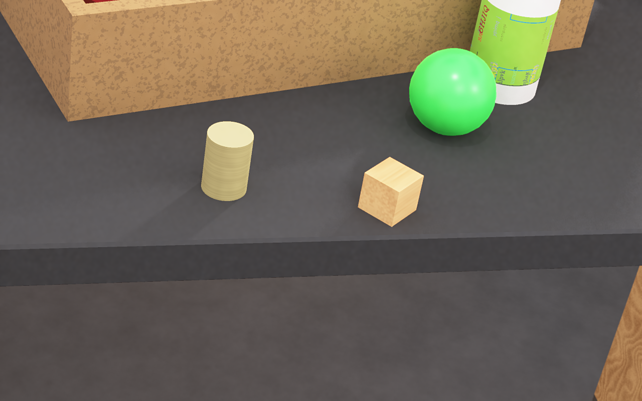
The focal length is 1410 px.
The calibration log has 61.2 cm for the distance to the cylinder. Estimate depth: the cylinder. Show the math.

Depth = 61.2 cm (as stated)
Answer: 61.2 cm
